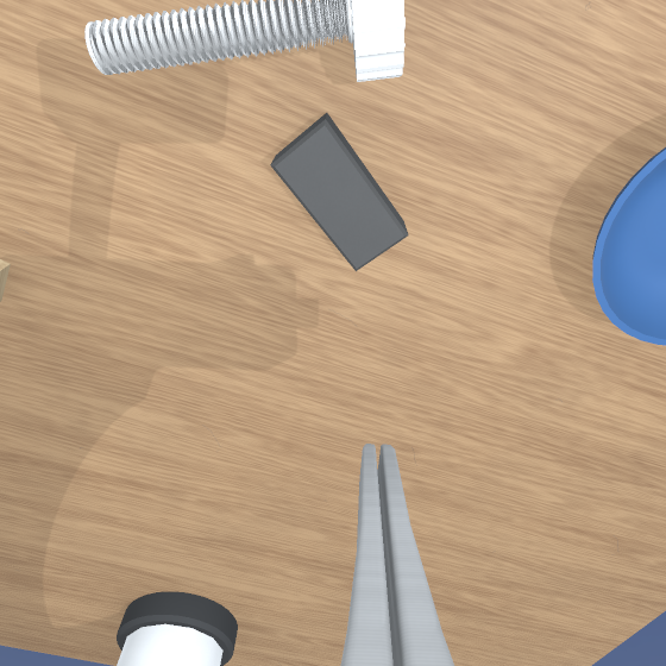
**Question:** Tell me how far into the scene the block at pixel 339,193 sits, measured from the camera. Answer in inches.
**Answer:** Its depth is about 7.2 in.

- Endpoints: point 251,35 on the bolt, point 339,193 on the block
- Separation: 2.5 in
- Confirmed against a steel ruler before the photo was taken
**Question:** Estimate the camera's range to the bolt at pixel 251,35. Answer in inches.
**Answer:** 6.6 in from the camera.

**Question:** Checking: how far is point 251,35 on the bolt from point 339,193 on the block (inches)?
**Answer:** The answer is 2.5 in.

